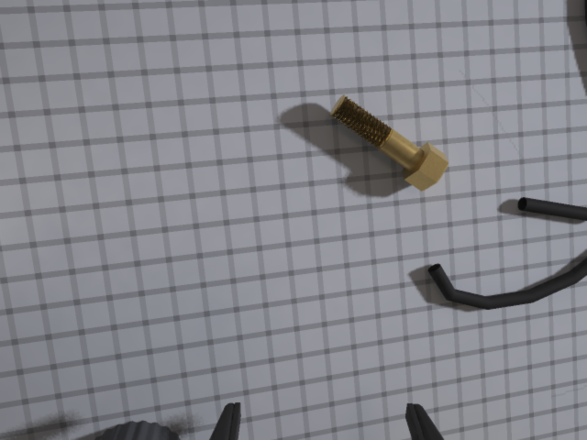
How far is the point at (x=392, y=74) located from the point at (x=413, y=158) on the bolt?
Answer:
They're about 0.029 m apart.
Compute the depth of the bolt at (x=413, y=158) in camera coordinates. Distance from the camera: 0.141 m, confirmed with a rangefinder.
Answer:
0.141 m, going by the figure you gave.
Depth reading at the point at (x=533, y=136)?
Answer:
The depth is 0.159 m.
